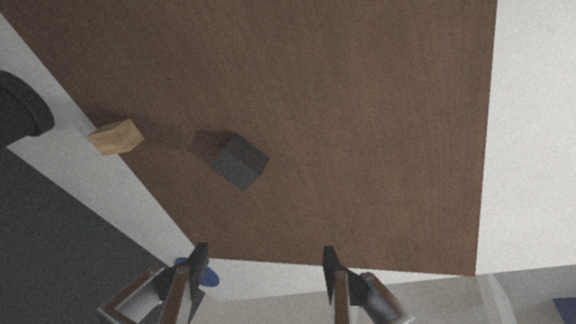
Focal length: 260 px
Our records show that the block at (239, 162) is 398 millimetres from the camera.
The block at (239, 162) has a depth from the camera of 398 millimetres.
